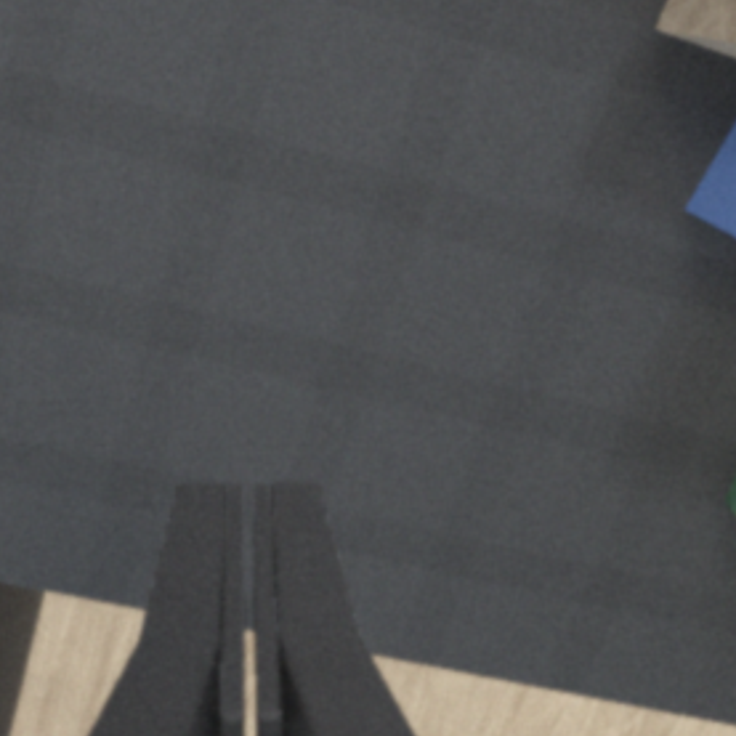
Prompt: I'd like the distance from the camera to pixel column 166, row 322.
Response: It's about 0.22 meters away.

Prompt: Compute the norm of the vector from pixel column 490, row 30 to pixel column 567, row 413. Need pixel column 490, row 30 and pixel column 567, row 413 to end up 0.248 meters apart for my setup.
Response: Close to 0.089 meters.

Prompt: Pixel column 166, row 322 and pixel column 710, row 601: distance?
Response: Straight line: 0.156 meters.

